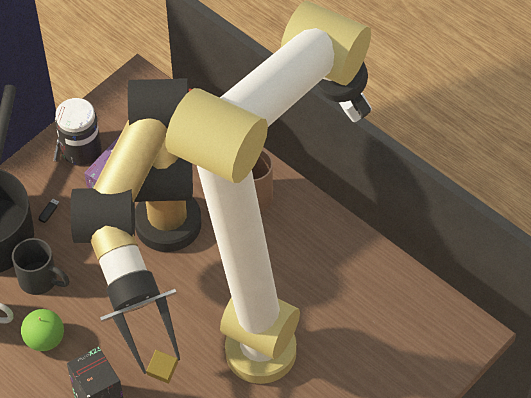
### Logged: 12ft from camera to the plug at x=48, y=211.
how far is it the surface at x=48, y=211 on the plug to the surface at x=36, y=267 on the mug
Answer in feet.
0.5ft

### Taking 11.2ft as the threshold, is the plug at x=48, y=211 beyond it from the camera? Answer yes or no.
yes

